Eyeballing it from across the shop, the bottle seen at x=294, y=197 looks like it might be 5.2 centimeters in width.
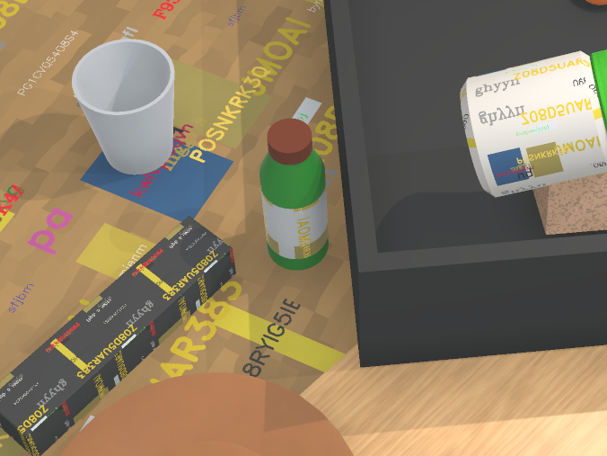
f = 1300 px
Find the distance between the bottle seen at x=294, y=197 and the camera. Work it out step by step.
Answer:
True size ≈ 4.4 cm
Edges: (262, 196), (325, 191)
Apparent size = √((325 − 262)² + (196 − 191)²) = 63 px
Distance = focal length × true size / apparent size = 1300 × 4.4 / 63 = 90.8 cm
